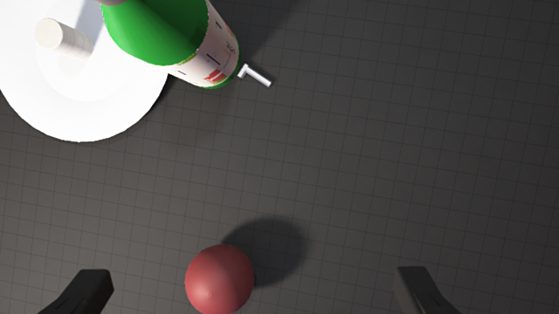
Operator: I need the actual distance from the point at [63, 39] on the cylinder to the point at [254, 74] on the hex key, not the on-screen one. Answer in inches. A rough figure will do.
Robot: 7
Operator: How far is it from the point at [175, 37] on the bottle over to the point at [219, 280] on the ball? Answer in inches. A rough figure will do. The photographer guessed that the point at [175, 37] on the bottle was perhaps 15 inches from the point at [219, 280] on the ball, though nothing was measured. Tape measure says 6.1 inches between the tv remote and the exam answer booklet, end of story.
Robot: 8
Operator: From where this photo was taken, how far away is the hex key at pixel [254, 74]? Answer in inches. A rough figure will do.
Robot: 13
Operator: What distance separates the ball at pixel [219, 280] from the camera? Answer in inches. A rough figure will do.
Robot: 12
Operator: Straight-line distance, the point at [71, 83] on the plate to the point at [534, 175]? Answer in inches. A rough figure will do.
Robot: 19
